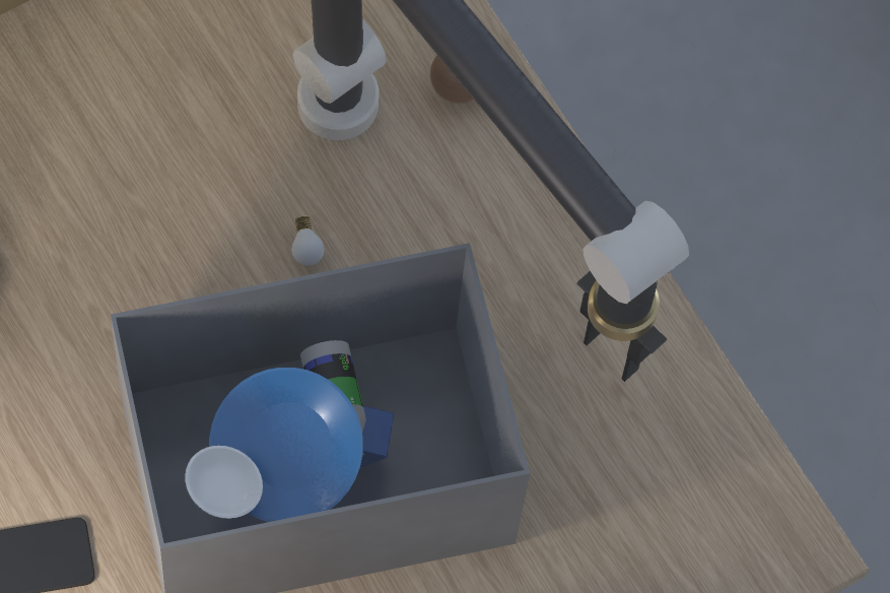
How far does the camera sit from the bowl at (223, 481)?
3.3 m
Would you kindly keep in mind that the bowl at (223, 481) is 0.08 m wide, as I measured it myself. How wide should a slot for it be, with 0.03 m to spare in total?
0.11 m
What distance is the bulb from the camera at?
3.52 m
